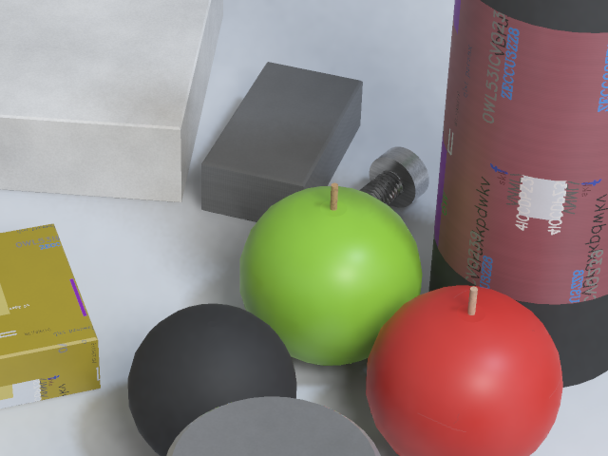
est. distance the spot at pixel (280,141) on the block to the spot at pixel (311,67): 3.8 in
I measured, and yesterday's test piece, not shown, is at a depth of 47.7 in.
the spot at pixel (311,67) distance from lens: 32.8 in
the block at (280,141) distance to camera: 29.4 in
